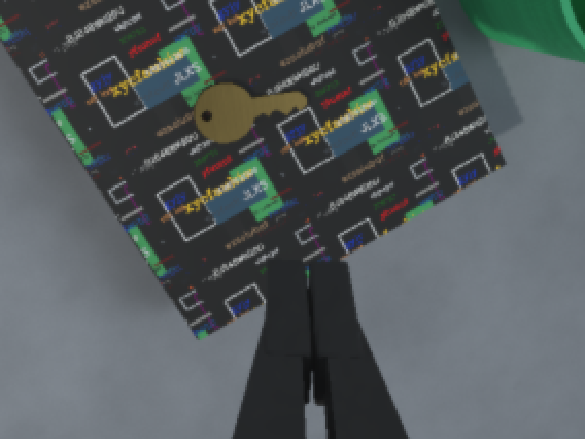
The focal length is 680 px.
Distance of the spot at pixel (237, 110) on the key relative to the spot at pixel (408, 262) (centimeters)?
12 cm
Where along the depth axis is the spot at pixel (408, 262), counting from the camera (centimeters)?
32.1 cm
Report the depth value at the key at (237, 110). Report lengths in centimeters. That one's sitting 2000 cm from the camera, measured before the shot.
I think there's been a mix-up: it looks like 24.4 cm, not 2000 cm.
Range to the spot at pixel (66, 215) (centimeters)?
28.1 cm
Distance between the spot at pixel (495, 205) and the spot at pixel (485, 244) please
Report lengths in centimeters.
1.9 cm
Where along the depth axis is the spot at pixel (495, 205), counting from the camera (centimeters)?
31.9 cm
